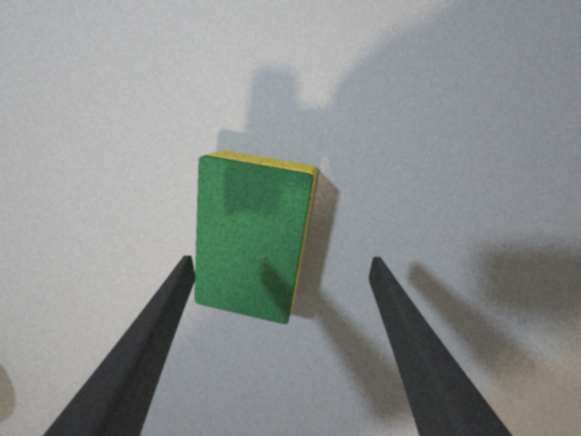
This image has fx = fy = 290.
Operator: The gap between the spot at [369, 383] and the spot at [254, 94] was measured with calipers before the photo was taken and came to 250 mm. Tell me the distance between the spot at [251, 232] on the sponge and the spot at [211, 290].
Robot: 55 mm
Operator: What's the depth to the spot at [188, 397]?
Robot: 296 mm
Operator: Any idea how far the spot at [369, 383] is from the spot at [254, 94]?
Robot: 250 mm
